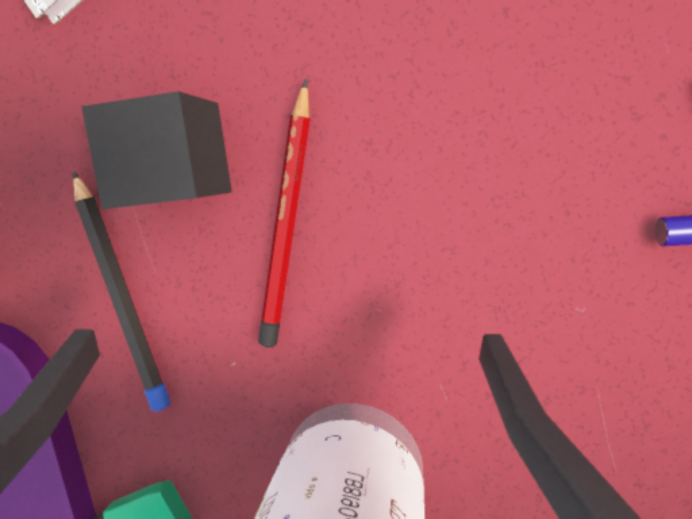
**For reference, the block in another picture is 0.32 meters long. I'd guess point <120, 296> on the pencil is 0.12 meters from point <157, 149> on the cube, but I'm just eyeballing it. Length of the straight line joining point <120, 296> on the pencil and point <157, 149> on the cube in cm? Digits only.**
7.3

